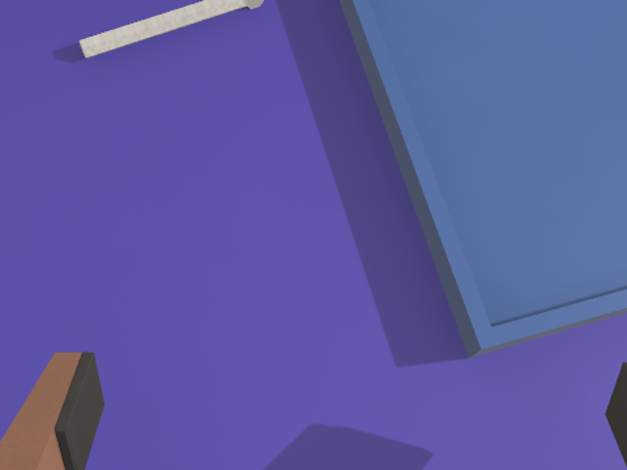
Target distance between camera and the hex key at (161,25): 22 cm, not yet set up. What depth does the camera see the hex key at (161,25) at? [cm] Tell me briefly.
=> Relative to the camera, the hex key at (161,25) sits at a depth of 20.3 centimetres.
